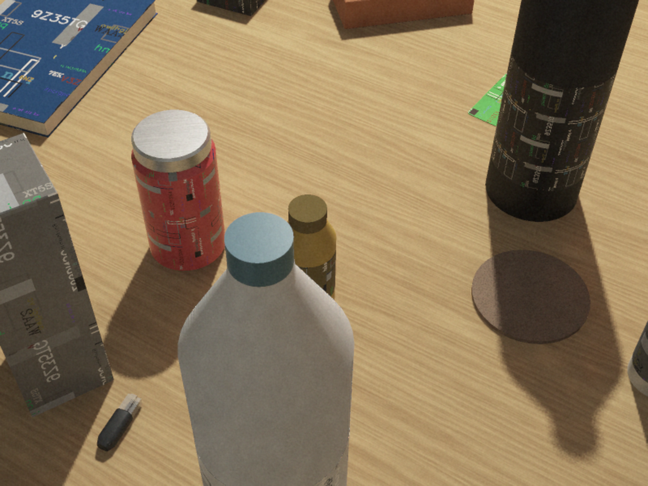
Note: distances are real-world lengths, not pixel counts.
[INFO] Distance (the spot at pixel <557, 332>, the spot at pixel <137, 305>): 35.2 centimetres
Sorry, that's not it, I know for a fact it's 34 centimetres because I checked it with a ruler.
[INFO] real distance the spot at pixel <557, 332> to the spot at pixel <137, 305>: 34 centimetres
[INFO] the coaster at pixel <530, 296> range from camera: 73.1 centimetres
